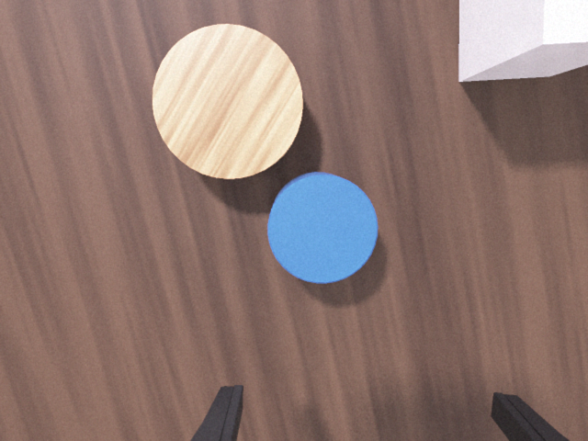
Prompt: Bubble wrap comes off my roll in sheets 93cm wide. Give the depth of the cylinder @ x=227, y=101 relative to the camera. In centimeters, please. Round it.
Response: around 13cm

